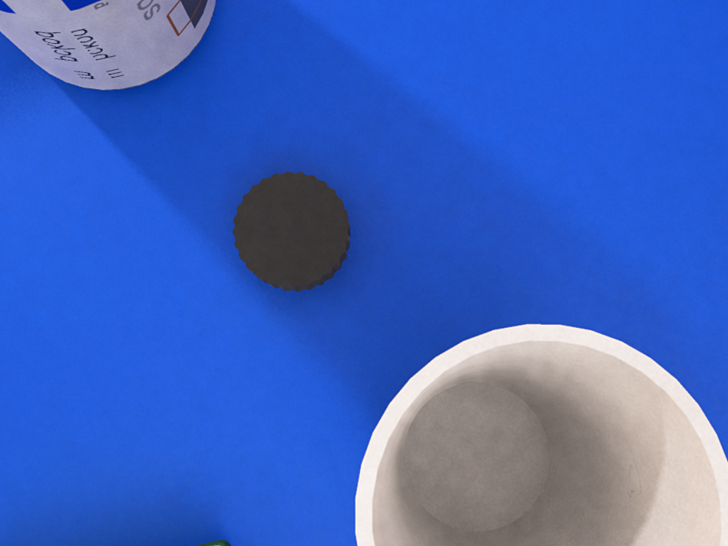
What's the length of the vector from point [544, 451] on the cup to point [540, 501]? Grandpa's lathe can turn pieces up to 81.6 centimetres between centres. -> 1.4 centimetres.
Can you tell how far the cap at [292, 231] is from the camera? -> 22.5 centimetres.
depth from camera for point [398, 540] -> 17.3 centimetres.
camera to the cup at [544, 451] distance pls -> 23 centimetres.
